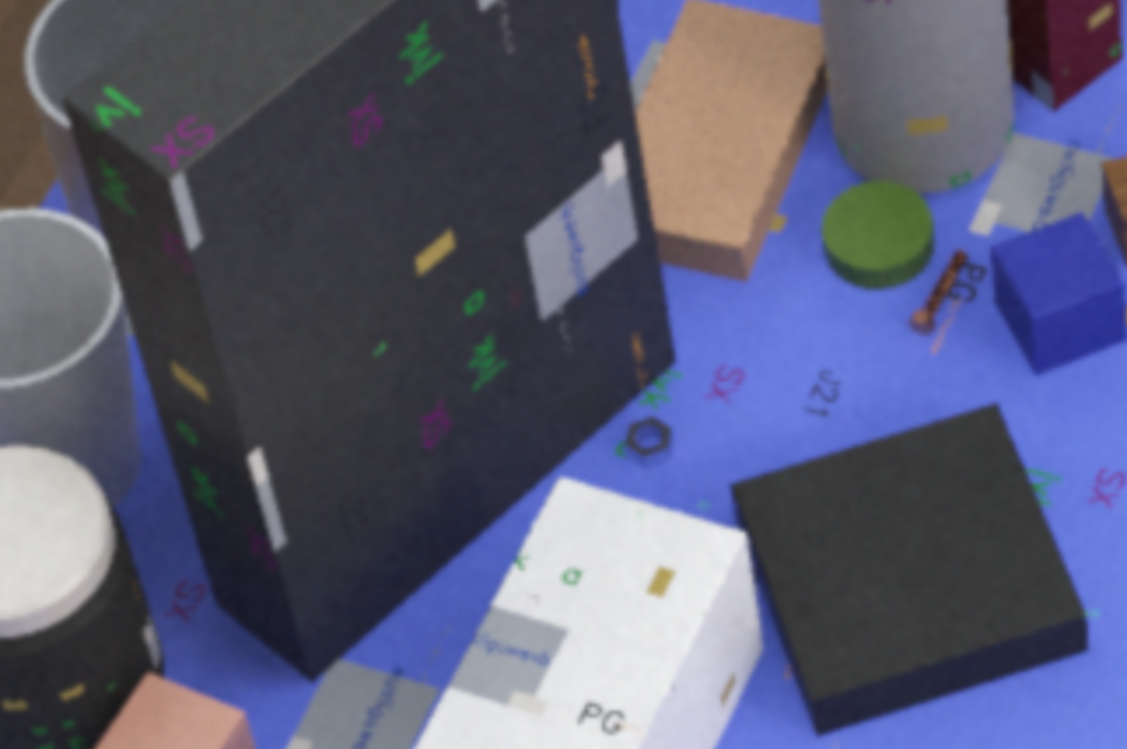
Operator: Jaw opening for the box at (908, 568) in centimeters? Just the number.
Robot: 10
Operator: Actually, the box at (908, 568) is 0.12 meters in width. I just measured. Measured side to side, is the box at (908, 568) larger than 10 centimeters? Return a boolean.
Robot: True
